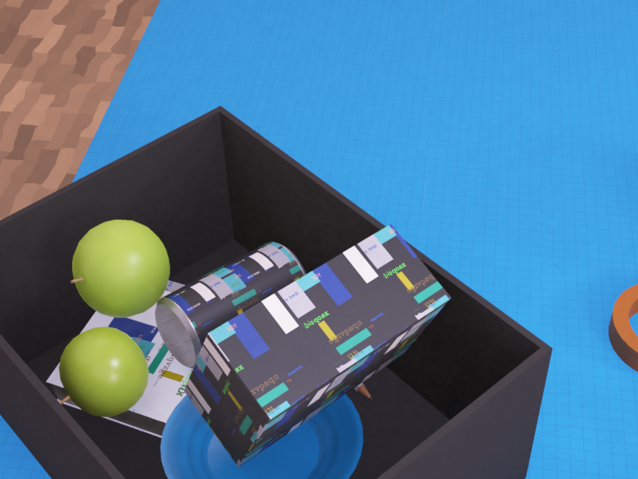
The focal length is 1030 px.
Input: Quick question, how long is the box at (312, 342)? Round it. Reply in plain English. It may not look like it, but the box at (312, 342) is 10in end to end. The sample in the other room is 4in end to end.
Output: Based on your figure, 10in.
